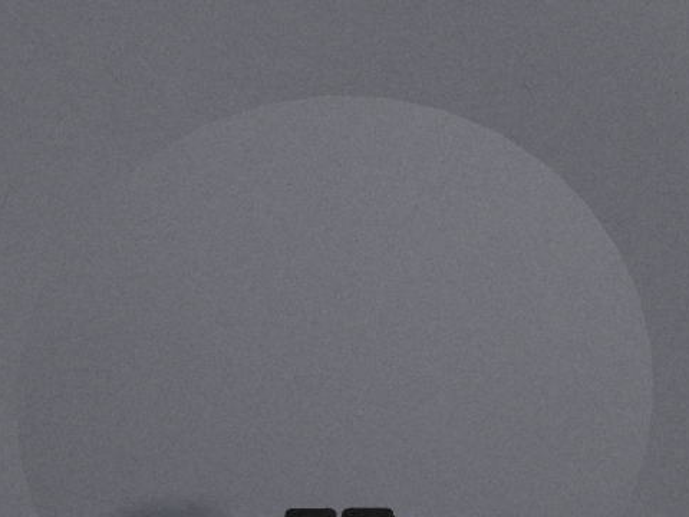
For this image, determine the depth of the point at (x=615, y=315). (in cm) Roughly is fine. 13
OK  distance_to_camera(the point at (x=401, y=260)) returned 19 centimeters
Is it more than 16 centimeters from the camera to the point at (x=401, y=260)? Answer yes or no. Yes
